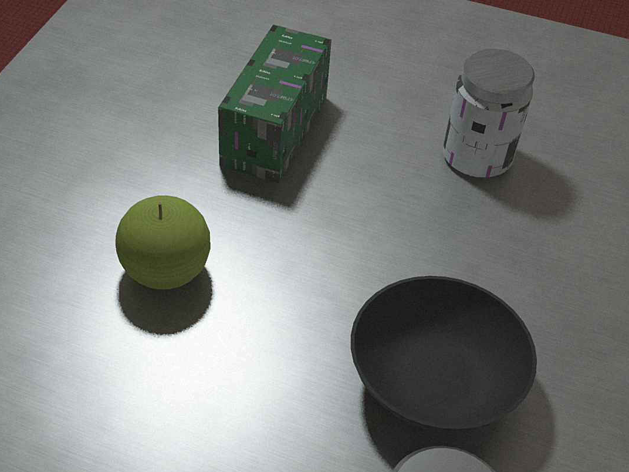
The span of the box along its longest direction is 0.152 m.
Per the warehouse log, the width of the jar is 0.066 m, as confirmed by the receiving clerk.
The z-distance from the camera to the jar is 0.843 m.
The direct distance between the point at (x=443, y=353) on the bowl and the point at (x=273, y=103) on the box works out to 0.268 m.
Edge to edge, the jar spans 0.066 m.
